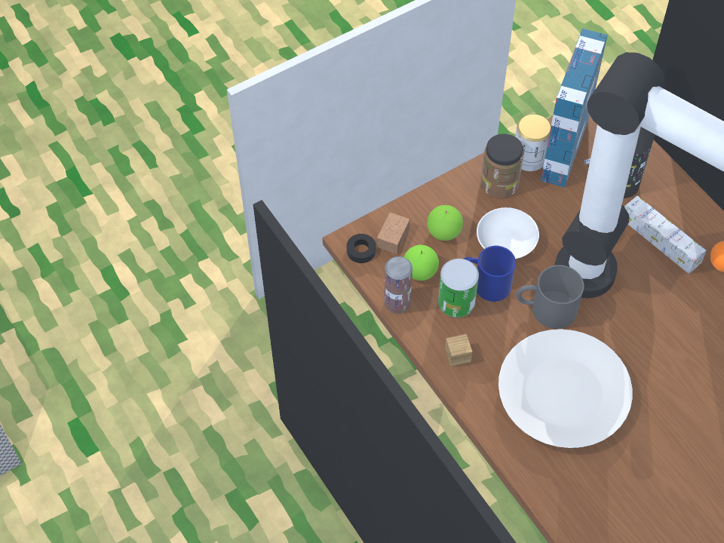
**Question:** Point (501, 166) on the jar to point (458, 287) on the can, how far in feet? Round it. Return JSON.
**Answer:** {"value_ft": 1}

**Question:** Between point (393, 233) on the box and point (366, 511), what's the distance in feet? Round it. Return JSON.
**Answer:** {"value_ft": 2}

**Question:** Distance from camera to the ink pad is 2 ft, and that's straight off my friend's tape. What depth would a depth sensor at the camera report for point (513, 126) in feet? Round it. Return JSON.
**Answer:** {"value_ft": 12}

